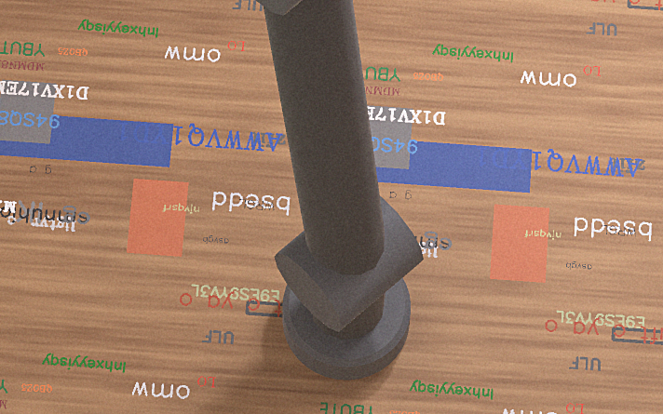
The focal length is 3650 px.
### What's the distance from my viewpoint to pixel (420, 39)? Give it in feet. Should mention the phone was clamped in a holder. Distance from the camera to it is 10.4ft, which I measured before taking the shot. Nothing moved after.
10.4ft

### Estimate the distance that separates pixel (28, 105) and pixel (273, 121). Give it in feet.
approximately 0.7ft

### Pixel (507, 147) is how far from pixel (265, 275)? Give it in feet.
approximately 0.8ft

